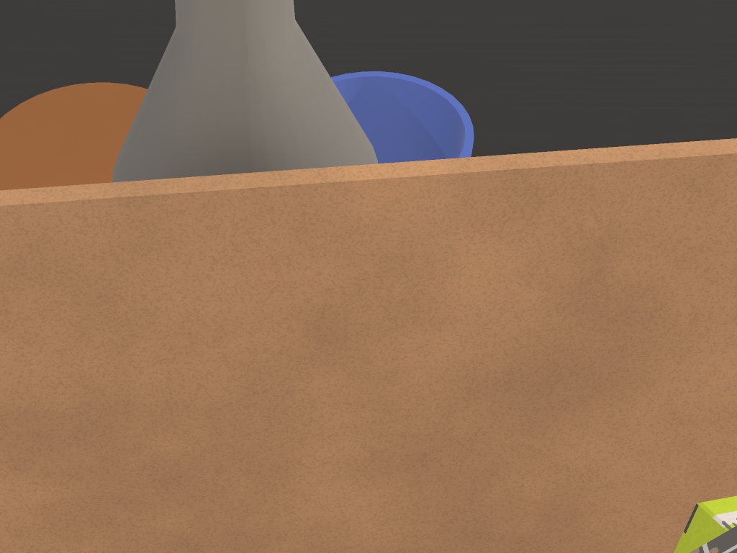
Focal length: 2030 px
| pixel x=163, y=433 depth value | 0.583 m. |
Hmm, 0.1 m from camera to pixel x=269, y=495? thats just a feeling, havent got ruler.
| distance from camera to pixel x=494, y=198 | 0.533 m. |
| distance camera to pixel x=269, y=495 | 0.606 m. |
